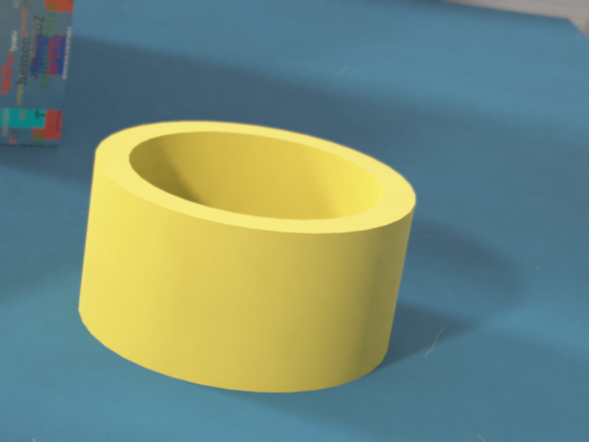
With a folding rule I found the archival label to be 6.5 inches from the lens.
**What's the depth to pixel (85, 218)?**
20.7 inches

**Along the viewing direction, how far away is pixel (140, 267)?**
16.4 inches

